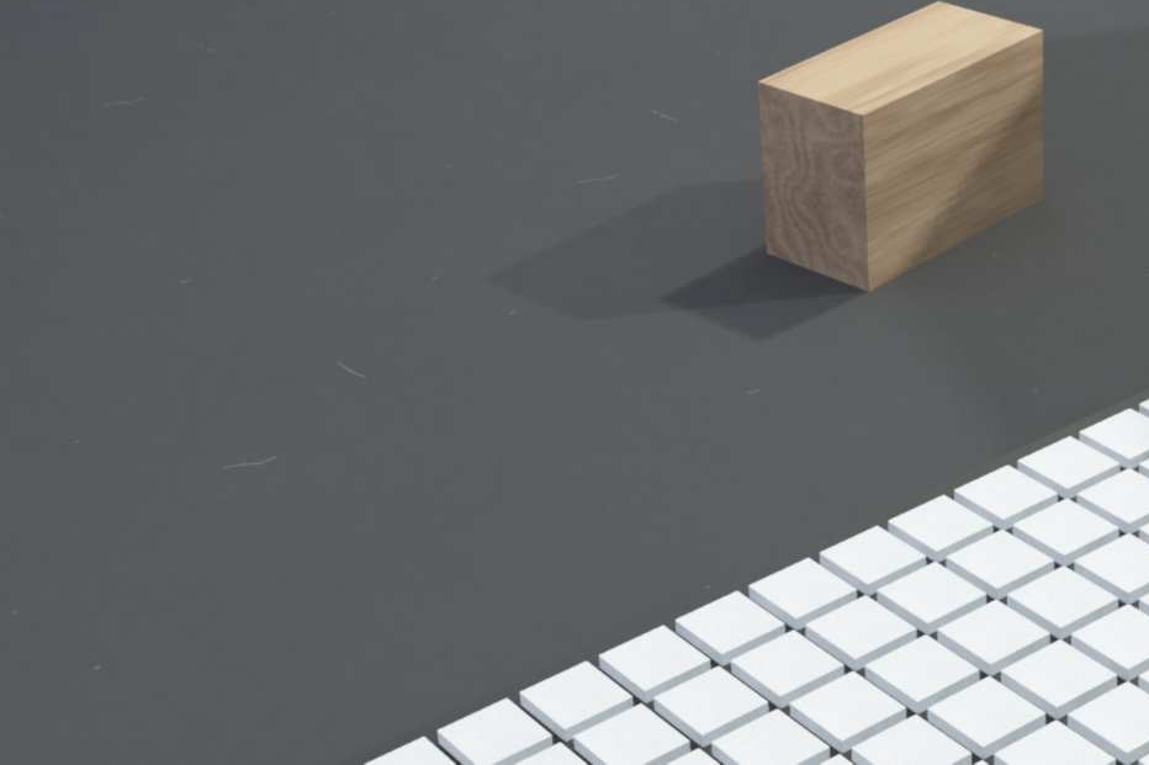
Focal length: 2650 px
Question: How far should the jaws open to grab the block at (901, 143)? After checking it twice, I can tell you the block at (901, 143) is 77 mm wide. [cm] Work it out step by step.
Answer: True span = 7.7 cm (your figure)
No estimate is needed, so the answer is 7.7 cm.
